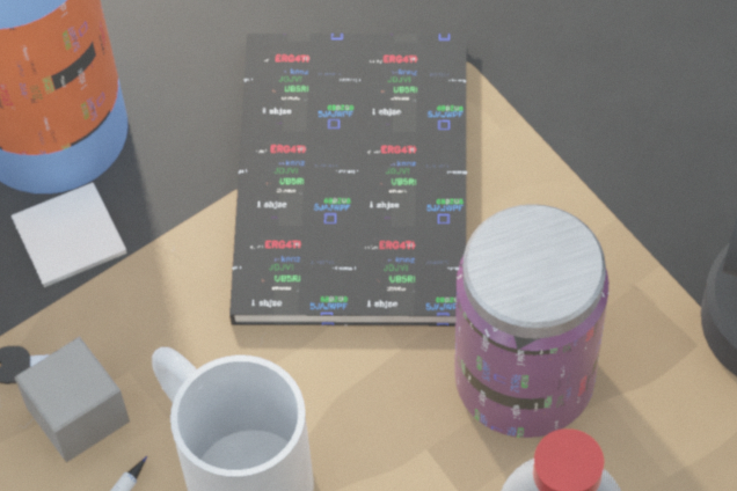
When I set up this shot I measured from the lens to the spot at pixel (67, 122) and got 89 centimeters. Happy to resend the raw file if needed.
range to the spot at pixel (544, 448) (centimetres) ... 69.8
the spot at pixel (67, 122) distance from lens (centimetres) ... 89
